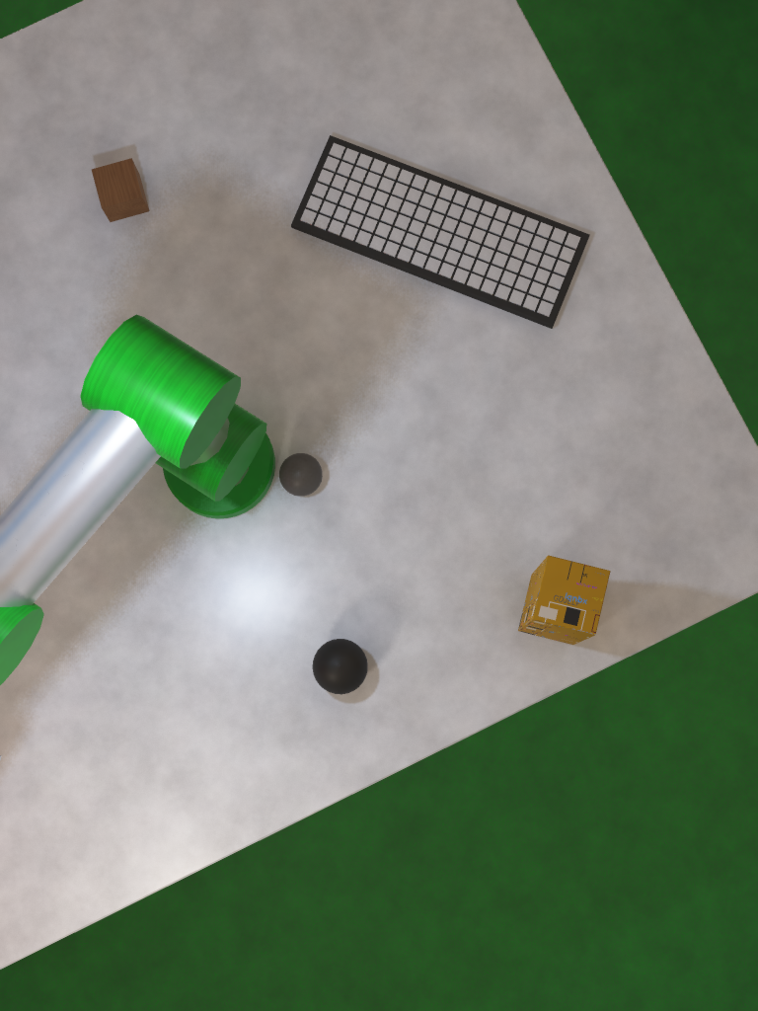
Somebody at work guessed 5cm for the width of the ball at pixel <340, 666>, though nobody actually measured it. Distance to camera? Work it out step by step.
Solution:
True size ≈ 6.5 cm
Edge pixels: (313, 666), (367, 666)
Apparent size = 367 − 313 = 54 px
Focal length ≈ 1430 px
Depth = focal length × true size / apparent size = 1430 × 6.5 / 54 = 172.1 cm
